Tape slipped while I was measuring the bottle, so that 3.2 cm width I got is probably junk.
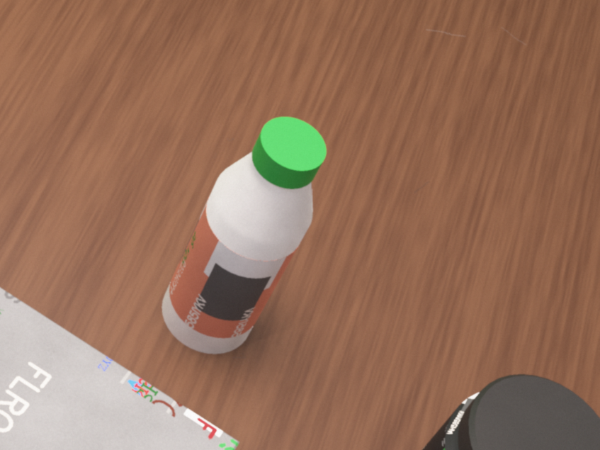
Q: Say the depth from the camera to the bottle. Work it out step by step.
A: Physical span: about 4.6 cm
Opposite edges: (201, 212), (291, 256)
Span in the image = sqrt((291 - 201)^2 + (256 - 212)^2) = 100 px
Focal length: about 1410 px
Depth = focal length * physical span / span in the image = 1410 * 4.6 / 100 = 64.9 cm
